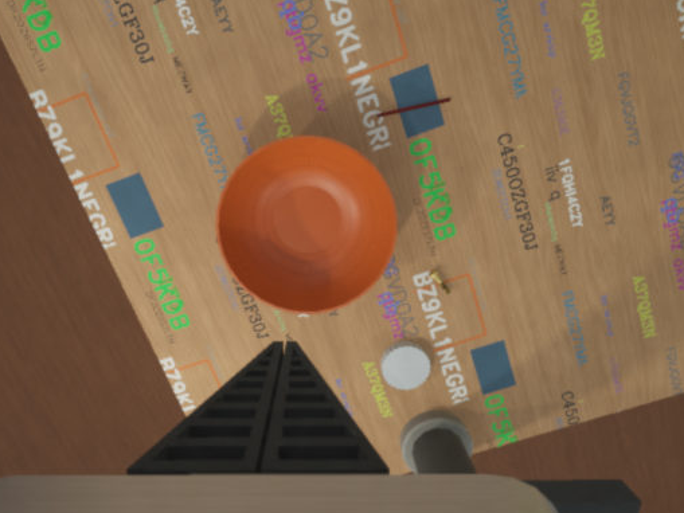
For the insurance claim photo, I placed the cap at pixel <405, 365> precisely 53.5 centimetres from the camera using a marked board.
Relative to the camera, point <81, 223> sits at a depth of 136.5 centimetres.
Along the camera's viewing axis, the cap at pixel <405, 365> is 53.5 centimetres out.
